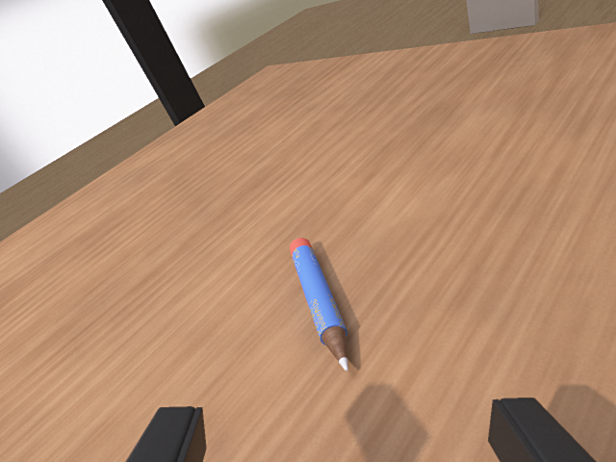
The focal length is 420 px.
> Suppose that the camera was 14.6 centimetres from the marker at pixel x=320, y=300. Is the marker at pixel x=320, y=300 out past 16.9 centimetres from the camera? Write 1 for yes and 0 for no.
0
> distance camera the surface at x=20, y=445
15.6 centimetres.
